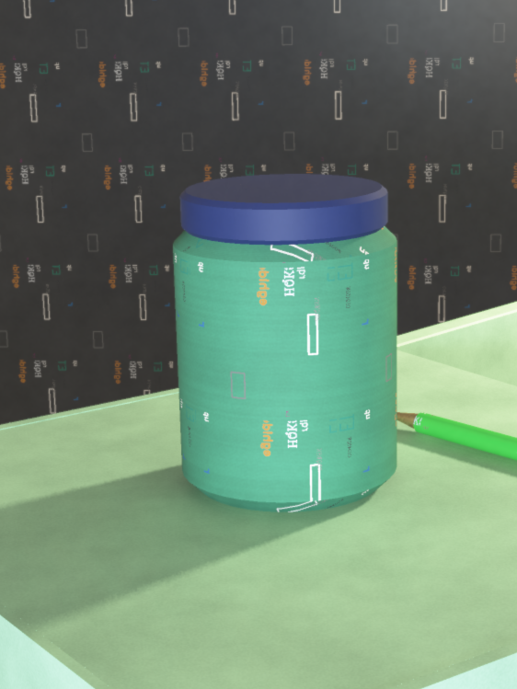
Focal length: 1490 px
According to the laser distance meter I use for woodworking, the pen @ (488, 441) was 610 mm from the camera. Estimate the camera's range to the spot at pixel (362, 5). 2885 mm
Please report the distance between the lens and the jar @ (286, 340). 532 mm
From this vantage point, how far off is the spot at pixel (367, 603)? 473 mm
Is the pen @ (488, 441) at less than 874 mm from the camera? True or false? True
